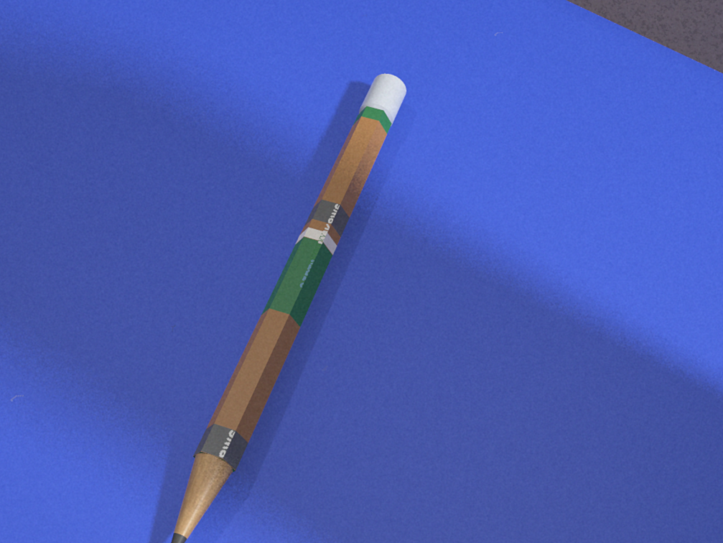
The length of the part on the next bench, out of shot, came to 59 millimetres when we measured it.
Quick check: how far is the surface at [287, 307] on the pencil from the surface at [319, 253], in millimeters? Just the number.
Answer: 17
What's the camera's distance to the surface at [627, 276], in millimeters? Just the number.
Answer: 224
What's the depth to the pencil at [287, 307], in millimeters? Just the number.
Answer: 207
